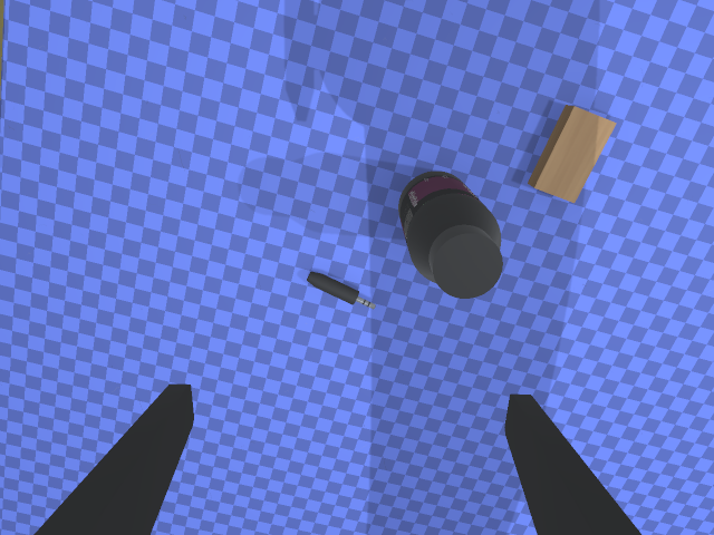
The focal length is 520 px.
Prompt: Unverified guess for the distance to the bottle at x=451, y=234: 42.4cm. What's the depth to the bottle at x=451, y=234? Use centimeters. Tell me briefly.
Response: 22.1cm, roughly.

